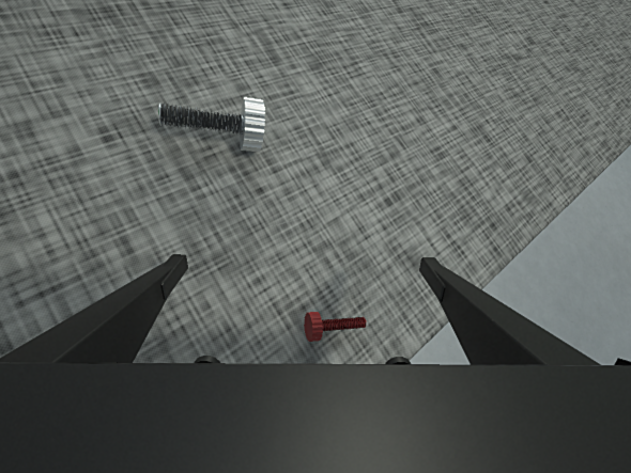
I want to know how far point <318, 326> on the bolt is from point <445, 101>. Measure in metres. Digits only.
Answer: 0.225
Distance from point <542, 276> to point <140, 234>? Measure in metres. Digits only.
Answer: 1.517
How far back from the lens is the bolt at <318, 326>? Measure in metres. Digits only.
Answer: 0.151
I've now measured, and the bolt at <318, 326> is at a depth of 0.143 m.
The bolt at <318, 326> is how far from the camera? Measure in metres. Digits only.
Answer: 0.143
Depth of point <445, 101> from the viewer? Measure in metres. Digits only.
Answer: 0.25
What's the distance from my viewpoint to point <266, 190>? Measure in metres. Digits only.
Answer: 0.172
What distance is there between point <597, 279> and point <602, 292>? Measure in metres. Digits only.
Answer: 0.054
